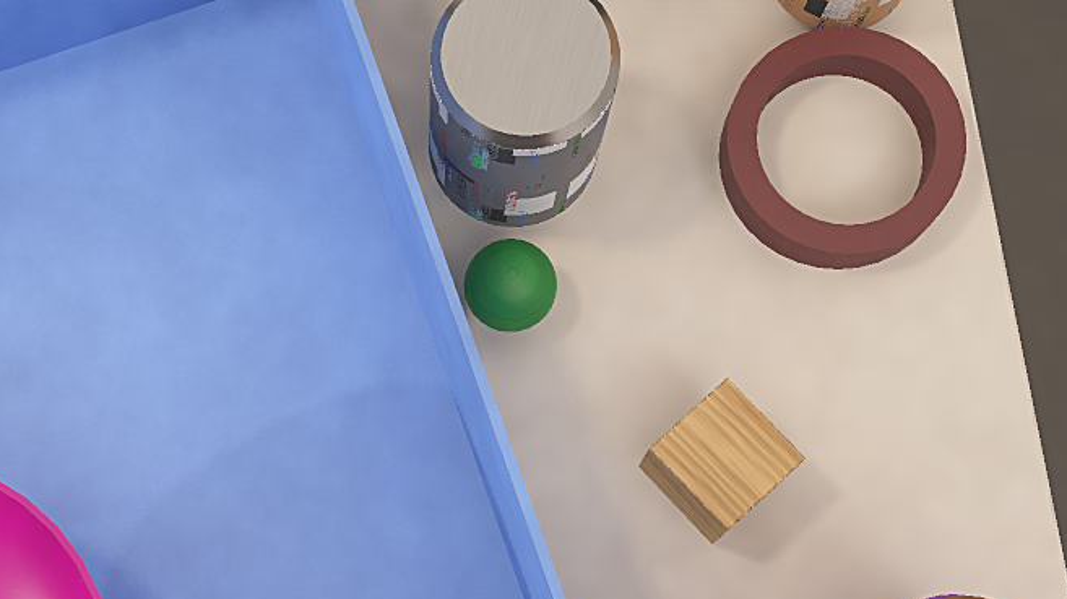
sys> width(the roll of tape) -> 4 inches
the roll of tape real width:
4 inches
